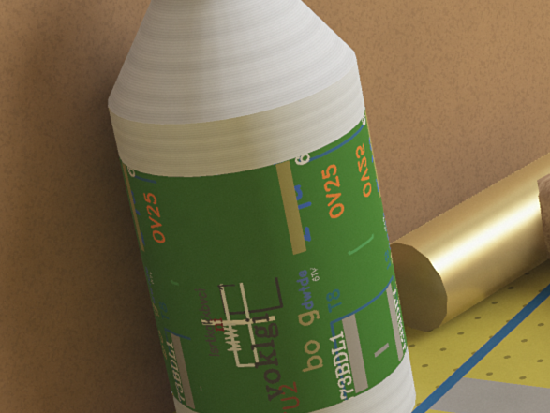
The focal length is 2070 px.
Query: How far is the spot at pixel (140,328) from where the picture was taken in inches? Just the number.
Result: 21
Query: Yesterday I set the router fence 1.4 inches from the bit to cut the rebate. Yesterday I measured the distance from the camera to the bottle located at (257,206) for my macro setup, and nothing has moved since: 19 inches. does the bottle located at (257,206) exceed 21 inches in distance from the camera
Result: nope
